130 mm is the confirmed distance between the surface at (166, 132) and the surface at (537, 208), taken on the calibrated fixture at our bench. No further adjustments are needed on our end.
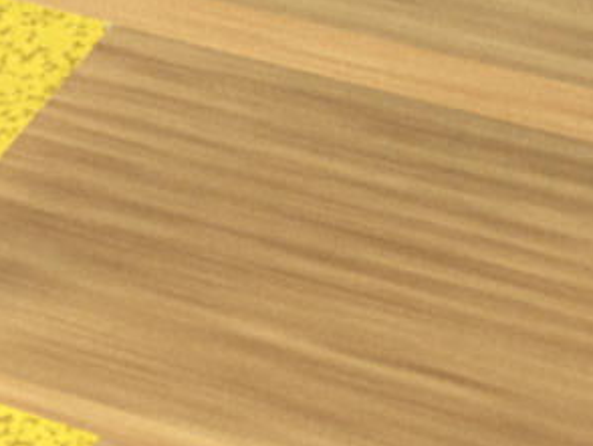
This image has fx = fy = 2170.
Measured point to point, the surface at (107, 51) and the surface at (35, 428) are 379 mm apart.
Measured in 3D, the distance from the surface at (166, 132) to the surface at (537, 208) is 130 mm.
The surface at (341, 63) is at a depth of 506 mm.
